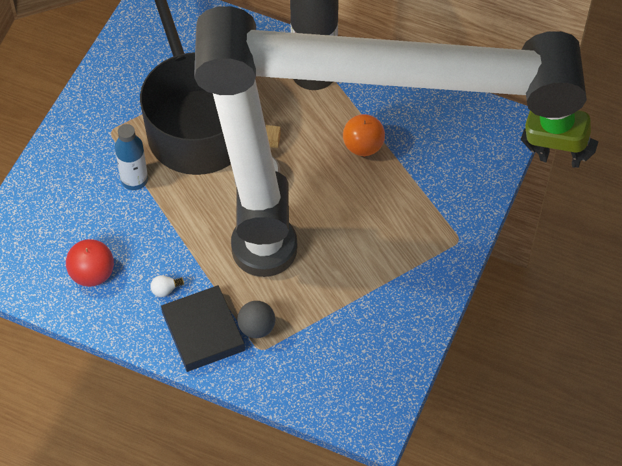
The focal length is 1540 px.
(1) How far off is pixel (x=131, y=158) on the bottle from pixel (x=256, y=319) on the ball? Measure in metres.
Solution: 0.38 m.
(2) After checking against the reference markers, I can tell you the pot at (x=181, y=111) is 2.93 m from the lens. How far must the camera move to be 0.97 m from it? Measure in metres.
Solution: 1.96 m.
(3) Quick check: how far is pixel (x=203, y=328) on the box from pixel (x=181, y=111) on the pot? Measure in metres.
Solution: 0.48 m.
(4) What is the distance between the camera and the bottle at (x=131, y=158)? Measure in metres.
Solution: 2.75 m.
